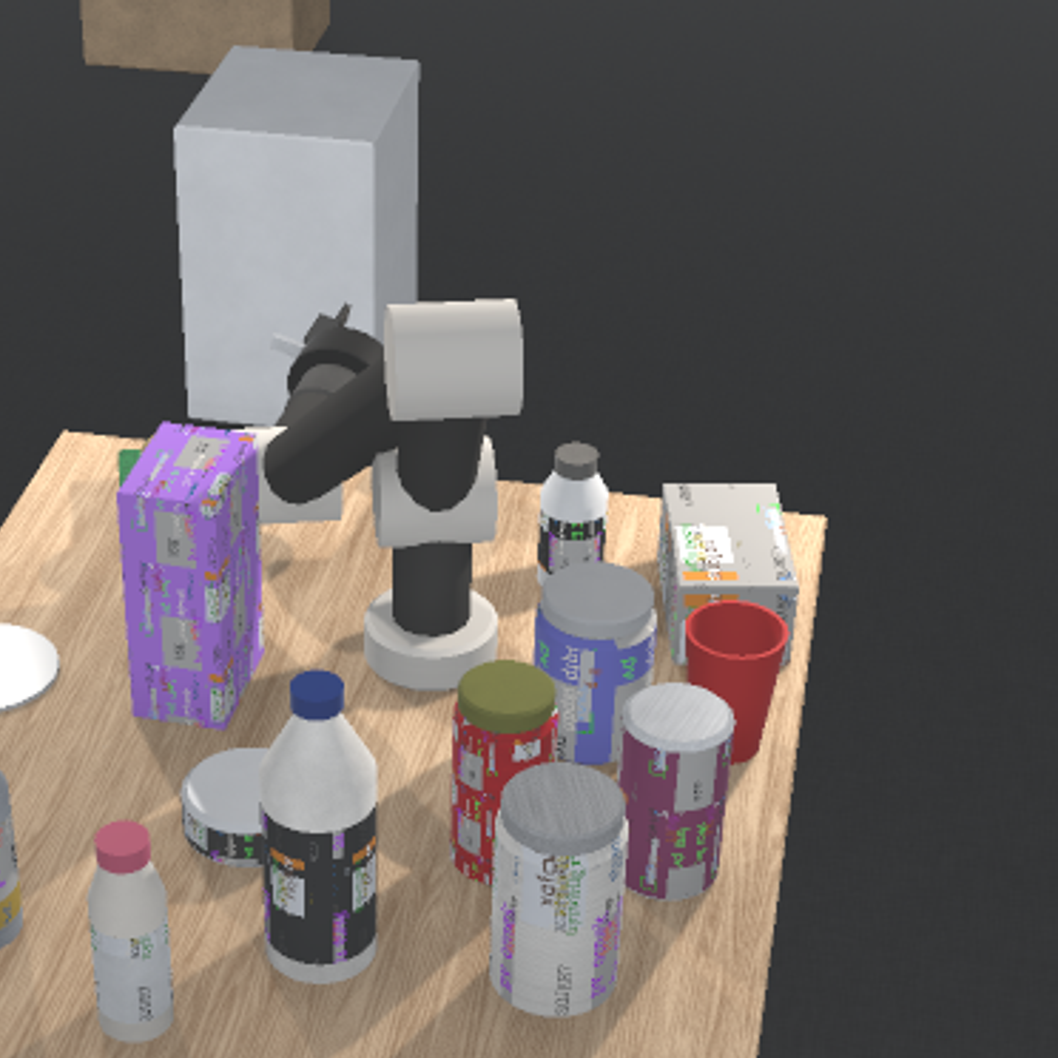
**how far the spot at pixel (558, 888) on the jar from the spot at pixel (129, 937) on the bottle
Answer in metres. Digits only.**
0.24

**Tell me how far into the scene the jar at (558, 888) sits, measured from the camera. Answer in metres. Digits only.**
1.31

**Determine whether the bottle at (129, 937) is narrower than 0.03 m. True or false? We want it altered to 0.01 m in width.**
false

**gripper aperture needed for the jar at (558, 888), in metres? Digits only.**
0.07

